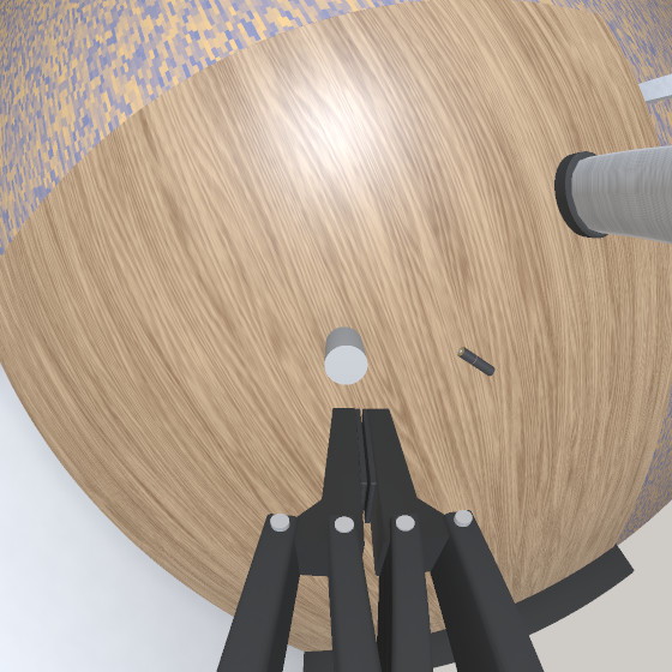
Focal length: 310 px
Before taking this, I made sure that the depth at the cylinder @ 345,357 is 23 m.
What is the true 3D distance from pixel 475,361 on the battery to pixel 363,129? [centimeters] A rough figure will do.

23 cm

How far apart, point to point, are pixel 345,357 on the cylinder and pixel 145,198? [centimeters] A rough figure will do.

23 cm

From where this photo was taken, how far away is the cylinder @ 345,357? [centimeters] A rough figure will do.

It looks closer to 23 cm, so I'd double-check that 23 m.

